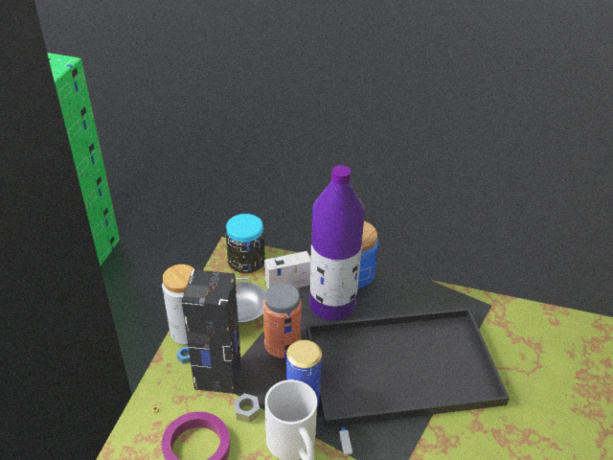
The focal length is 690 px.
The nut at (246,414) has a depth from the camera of 43 inches.
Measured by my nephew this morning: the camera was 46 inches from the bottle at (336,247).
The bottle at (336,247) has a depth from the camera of 46 inches.
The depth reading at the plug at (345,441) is 43 inches.
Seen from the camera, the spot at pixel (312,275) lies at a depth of 49 inches.
